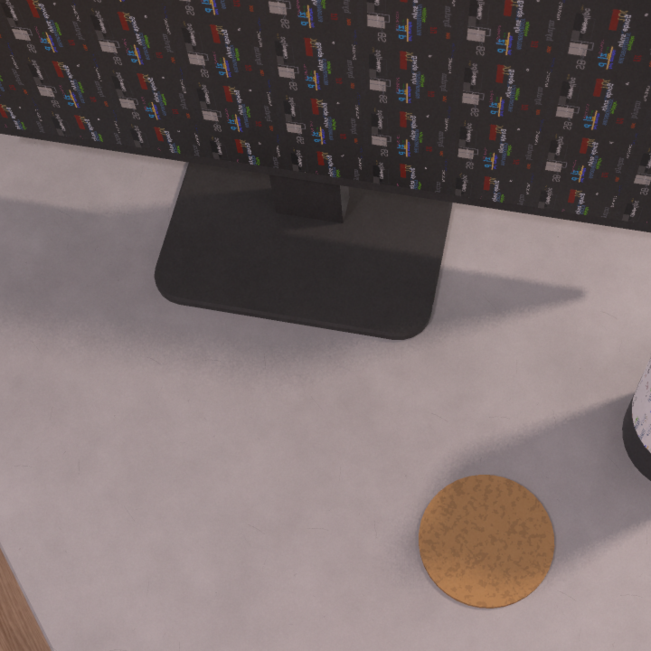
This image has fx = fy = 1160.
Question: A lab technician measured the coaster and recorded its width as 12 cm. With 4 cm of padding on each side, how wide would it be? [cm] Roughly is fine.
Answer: 20 cm

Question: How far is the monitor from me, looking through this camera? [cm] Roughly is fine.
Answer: around 100 cm

